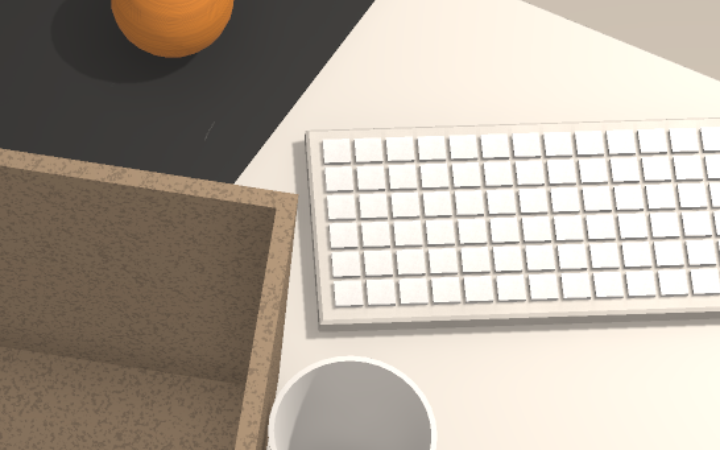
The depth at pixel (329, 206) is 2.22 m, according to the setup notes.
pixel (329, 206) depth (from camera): 2.22 m
